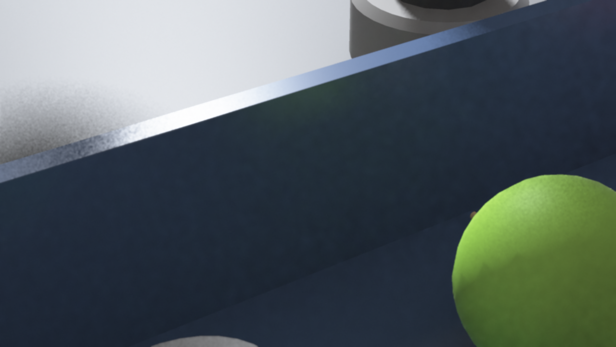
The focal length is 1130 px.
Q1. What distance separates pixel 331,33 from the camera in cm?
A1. Approximately 54.1 centimetres.

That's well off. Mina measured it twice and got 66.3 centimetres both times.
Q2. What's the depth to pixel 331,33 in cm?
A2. Using the given value, 66.3 centimetres.

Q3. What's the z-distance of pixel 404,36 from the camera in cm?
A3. The camera is 58.2 centimetres from pixel 404,36.

